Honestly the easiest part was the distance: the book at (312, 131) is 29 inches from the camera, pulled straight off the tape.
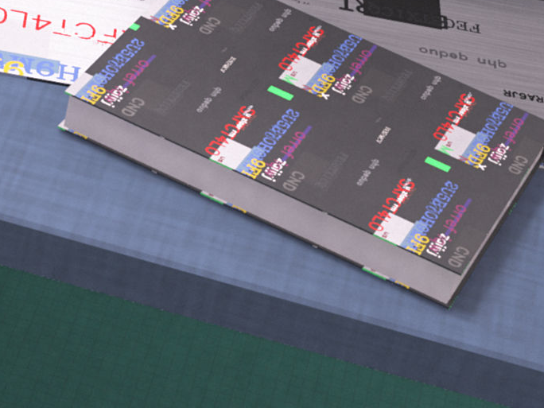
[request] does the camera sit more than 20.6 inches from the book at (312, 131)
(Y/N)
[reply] Y
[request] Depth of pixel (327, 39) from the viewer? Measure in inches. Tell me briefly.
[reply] That's 30.6 inches.
